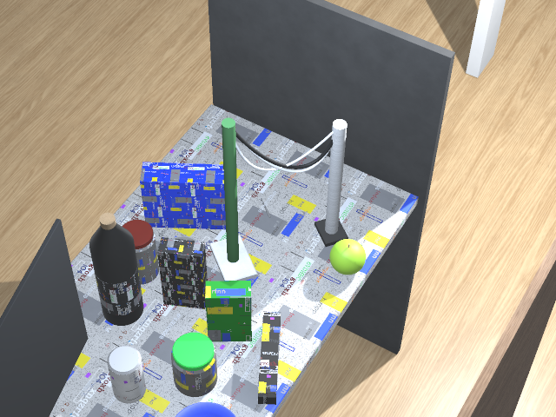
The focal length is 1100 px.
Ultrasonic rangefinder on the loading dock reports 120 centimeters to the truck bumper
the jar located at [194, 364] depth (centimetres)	215
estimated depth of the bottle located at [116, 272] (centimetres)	219
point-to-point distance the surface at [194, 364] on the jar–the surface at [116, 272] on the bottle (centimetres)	24
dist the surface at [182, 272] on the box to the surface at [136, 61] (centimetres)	177
